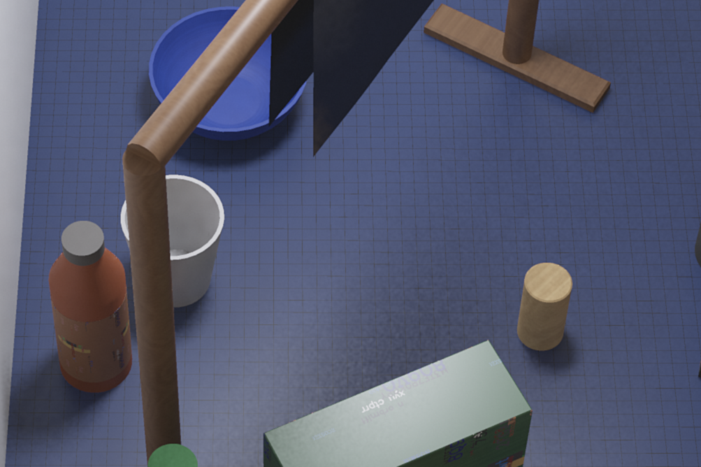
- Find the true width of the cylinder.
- 0.03 meters
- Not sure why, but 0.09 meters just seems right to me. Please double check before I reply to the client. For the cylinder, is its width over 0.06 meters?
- Nope
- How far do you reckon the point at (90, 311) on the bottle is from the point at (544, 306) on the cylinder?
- It's about 0.34 meters.
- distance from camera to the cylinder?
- Around 1.83 meters.
